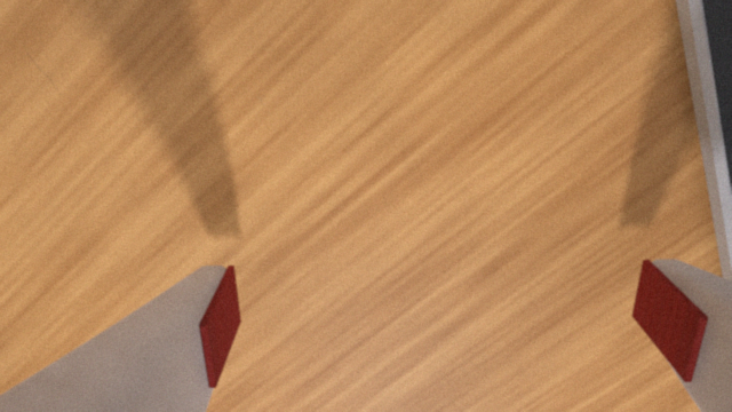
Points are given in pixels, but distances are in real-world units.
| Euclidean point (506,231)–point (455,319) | 1.2 inches |
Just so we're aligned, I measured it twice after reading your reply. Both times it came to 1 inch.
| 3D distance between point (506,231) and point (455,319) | 1 inch |
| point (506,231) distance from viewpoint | 4.8 inches |
